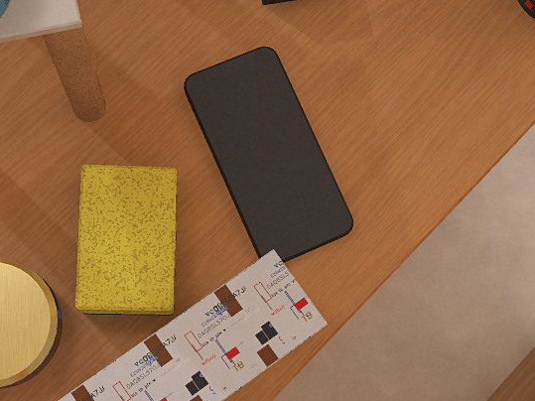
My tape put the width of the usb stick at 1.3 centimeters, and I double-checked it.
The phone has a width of 7.2 centimeters.
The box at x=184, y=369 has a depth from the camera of 61.3 centimeters.
